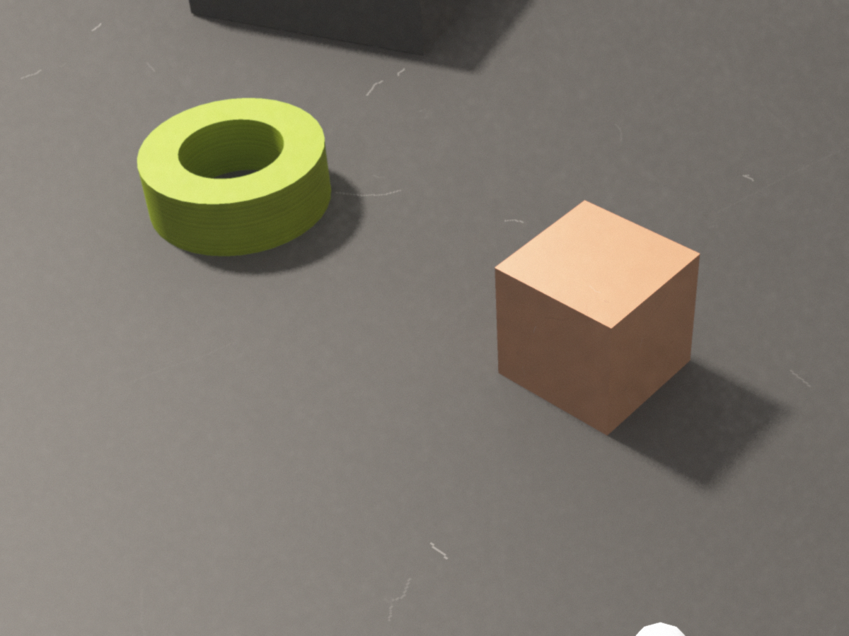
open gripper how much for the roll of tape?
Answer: Around 5.4 centimeters
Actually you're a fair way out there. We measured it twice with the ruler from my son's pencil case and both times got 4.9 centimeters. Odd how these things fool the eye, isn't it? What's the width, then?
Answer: 4.9 centimeters
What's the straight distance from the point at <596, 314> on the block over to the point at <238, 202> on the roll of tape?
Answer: Around 10.9 centimeters
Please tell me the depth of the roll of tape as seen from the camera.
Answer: Around 35 centimeters
